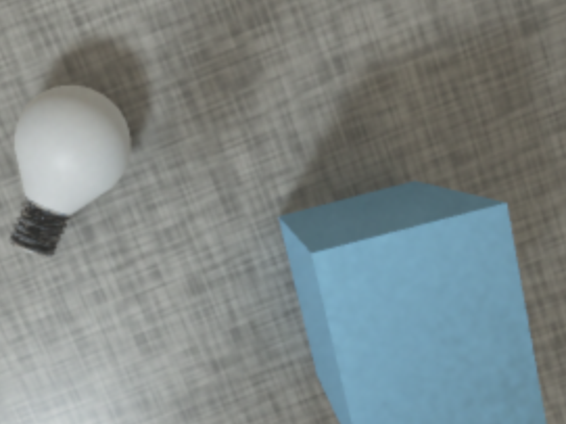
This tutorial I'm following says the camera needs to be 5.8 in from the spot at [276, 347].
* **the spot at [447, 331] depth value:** 5.4 in
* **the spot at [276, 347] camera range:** 7.5 in
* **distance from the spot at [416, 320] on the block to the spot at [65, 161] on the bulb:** 3.2 in
